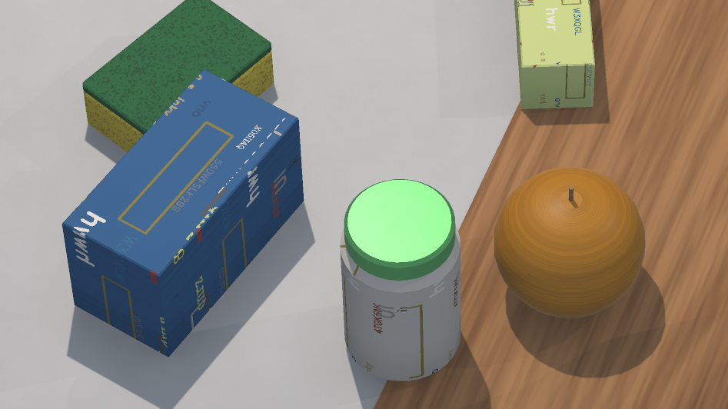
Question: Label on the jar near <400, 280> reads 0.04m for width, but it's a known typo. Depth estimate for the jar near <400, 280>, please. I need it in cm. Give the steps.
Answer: Actual span ~ 6.2 cm
Endpoints: (342, 280), (460, 279)
Span in the image = sqrt((460 - 342)**2 + (280 - 279)**2) = 118 px
Focal length ~ 3440 px
Distance = focal length * actual span / span in the image = 3440 * 6.2 / 118 = 180.7 cm
